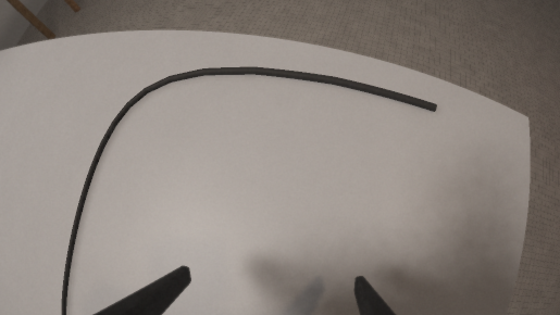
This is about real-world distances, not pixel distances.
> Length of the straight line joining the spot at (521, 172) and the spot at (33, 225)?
about 18.2 inches
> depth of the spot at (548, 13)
about 35 inches
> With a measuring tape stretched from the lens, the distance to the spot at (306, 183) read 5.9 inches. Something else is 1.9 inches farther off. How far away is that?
7.8 inches
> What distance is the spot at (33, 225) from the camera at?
about 7.2 inches
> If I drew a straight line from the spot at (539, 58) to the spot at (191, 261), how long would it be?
about 69.5 inches
